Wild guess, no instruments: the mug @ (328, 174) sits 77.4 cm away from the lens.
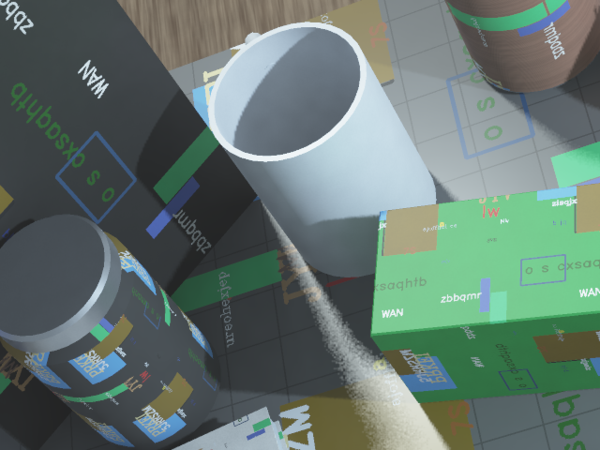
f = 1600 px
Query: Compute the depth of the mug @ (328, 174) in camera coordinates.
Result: 75.4 cm
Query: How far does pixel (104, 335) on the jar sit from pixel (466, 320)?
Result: 16.5 cm
